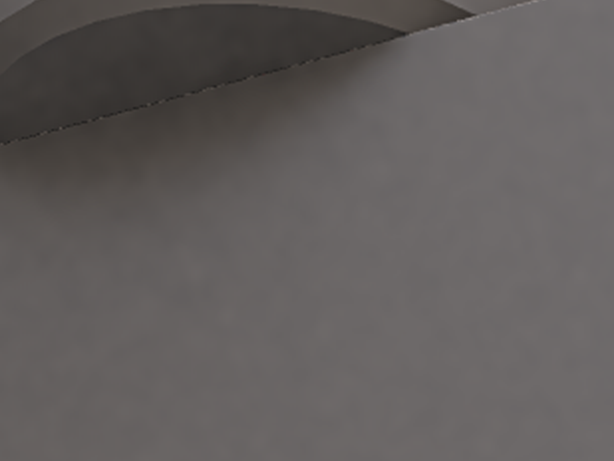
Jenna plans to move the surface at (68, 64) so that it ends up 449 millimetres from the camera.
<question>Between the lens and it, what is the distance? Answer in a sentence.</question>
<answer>The surface at (68, 64) has a depth from the camera of 238 millimetres.</answer>
